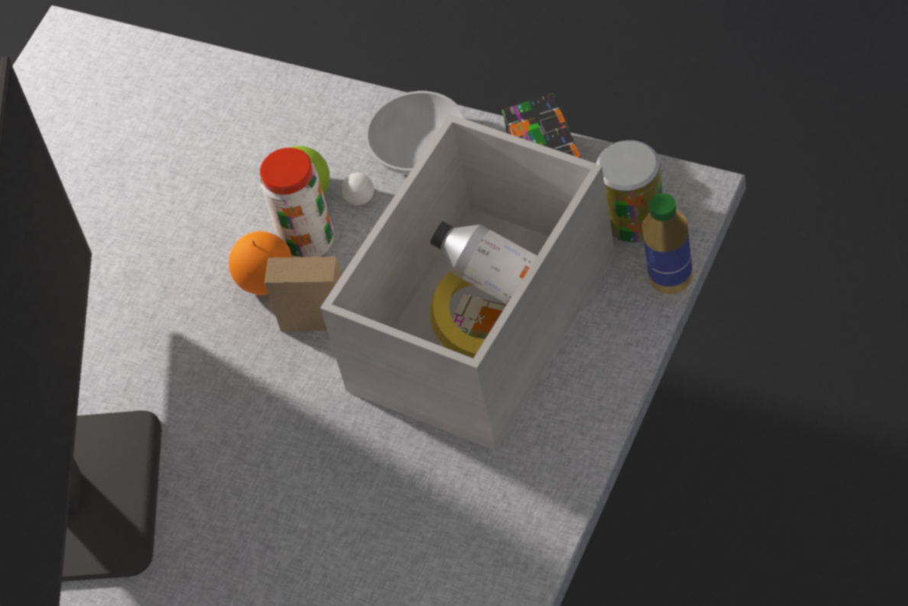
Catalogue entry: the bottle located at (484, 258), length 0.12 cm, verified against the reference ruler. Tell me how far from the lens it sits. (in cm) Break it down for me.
0.12 cm can't be right, so I'll go by the picture.
Physical size ~ 11.7 cm
Edge pixels: (435, 231), (522, 280)
Size in the image = sqrt((522 - 435)**2 + (280 - 231)**2) = 100 px
Focal length ~ 2560 px
Depth = focal length * physical size / size in the image = 2560 * 11.7 / 100 = 299.5 cm
